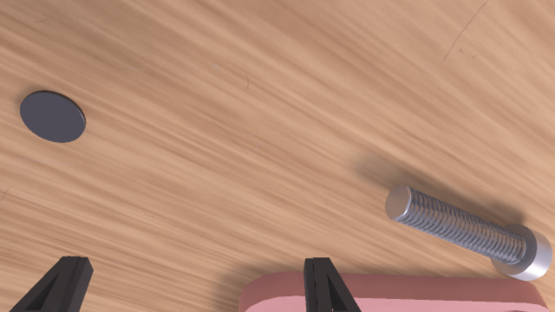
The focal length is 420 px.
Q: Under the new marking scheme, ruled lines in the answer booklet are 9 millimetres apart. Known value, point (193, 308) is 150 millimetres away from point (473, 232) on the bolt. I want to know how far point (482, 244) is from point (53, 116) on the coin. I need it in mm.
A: Approx. 174 millimetres.
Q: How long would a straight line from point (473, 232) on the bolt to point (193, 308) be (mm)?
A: 150 millimetres.
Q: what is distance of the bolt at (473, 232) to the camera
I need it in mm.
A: Approx. 171 millimetres.
